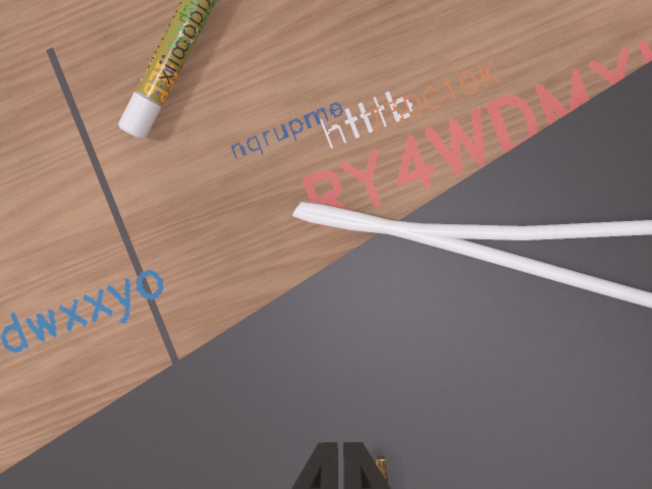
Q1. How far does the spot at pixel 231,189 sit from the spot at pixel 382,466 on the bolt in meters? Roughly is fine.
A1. Roughly 0.11 m

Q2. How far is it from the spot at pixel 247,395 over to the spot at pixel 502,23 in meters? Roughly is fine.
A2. Roughly 0.16 m

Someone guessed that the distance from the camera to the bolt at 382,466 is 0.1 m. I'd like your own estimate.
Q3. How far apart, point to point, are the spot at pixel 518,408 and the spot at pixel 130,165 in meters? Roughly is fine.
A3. Roughly 0.17 m

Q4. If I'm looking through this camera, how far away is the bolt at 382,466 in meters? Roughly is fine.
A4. Roughly 0.23 m

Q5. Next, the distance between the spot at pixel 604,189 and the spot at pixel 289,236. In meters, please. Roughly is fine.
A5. Roughly 0.11 m

